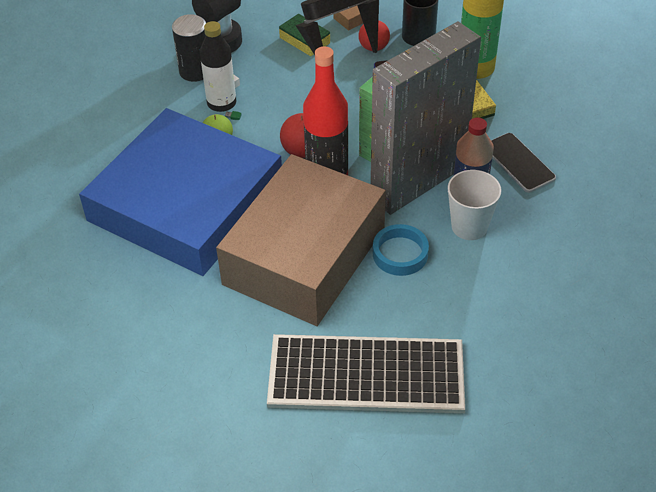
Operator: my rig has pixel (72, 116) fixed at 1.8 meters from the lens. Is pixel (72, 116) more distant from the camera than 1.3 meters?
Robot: yep
